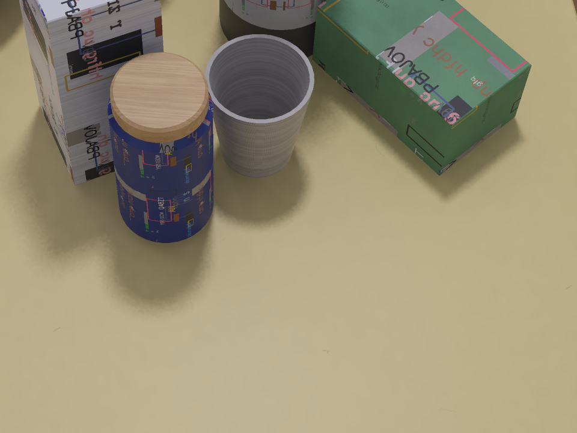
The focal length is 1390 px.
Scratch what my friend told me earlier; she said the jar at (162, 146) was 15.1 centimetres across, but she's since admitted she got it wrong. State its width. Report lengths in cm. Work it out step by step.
Depth ≈ 87.9 cm
Edges: (112, 148), (213, 147)
Apparent size = √((213 − 112)² + (148 − 147)²) = 101 px
Real size = depth × apparent size / focal length = 87.9 × 101 / 1390 = 6.4 cm
